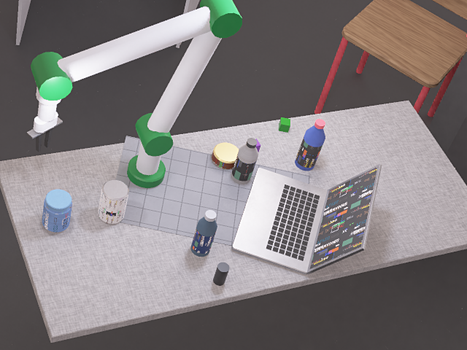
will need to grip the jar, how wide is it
0.08 metres

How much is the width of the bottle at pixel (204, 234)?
0.05 metres

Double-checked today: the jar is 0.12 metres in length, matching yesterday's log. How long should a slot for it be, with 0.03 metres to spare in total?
0.15 metres

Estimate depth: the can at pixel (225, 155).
3.12 metres

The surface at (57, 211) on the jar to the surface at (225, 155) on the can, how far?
0.61 metres

